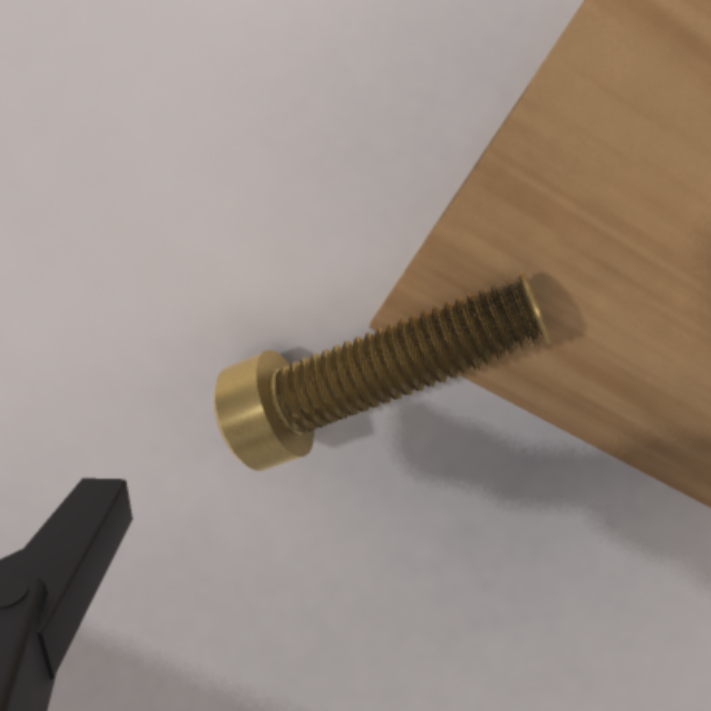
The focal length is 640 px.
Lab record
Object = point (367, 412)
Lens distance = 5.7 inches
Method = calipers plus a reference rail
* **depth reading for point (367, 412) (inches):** 5.7
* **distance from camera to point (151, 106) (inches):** 4.4
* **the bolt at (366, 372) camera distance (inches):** 4.6
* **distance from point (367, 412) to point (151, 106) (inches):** 3
